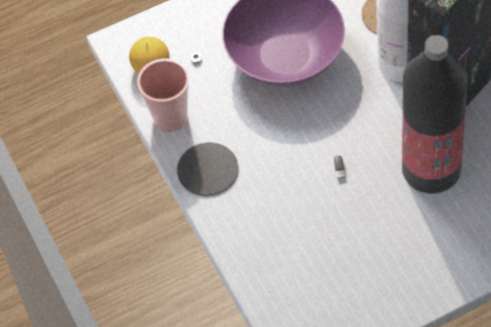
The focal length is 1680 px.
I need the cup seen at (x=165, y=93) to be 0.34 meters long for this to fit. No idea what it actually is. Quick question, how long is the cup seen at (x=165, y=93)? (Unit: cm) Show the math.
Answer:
Depth ≈ 247.5 cm
Edge pixels: (163, 59), (163, 130)
Span in pixels = 130 - 59 = 71 px
Actual span = depth · span in pixels / focal length = 247.5 · 71 / 1680 = 10.5 cm
